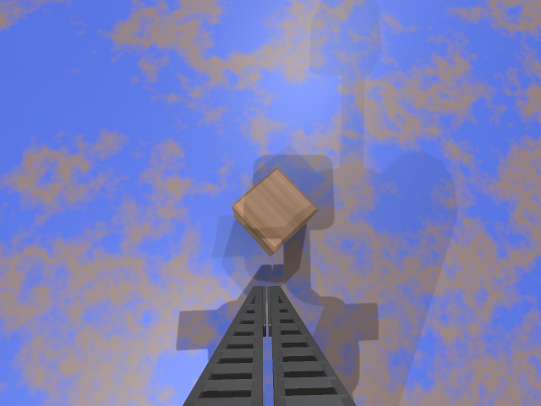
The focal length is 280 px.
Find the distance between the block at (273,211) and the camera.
~0.137 m
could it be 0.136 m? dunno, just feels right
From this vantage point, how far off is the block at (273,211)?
~0.137 m
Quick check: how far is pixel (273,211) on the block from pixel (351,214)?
~0.06 m
